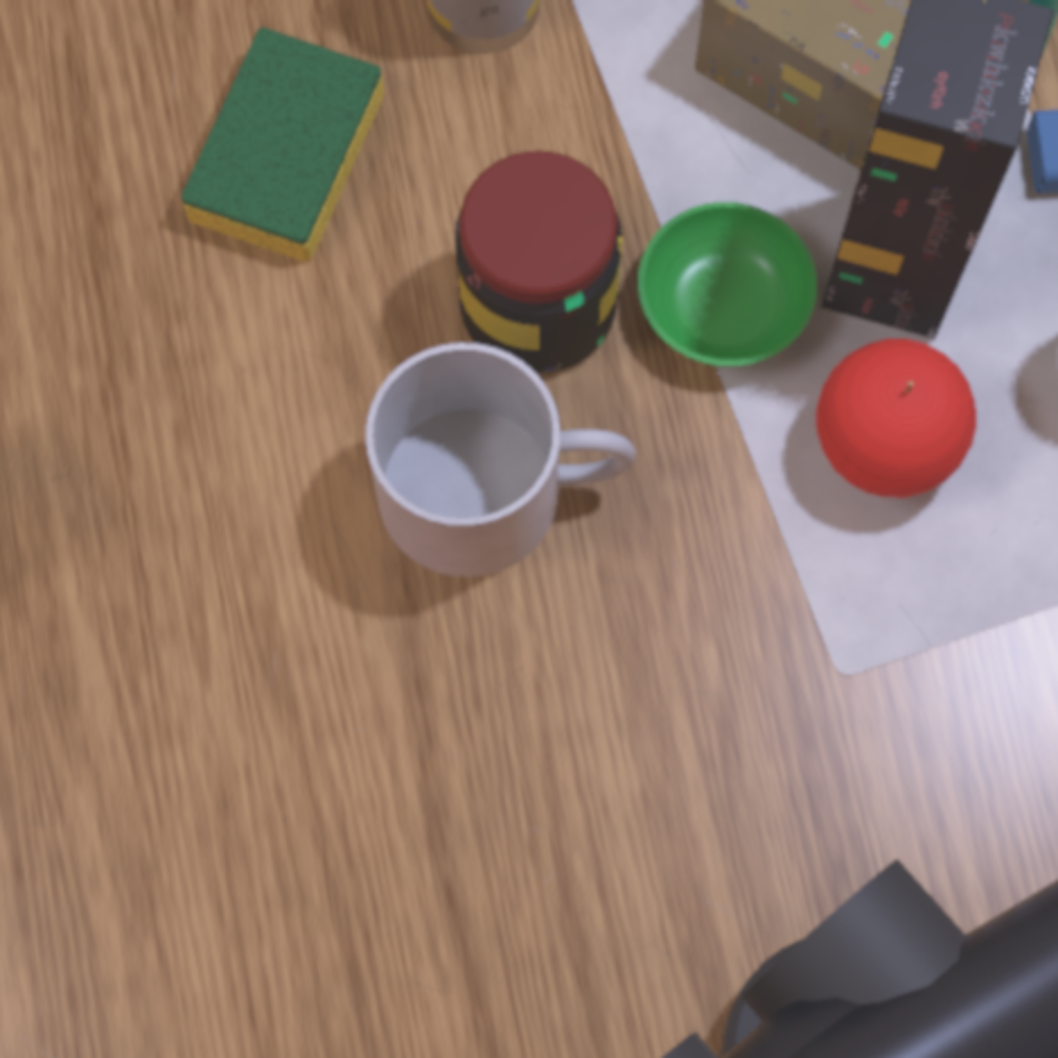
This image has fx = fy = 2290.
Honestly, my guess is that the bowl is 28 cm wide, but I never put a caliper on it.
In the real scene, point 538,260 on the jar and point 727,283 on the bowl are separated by 13.9 cm, point to point.
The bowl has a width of 8.7 cm.
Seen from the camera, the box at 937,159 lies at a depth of 99.1 cm.
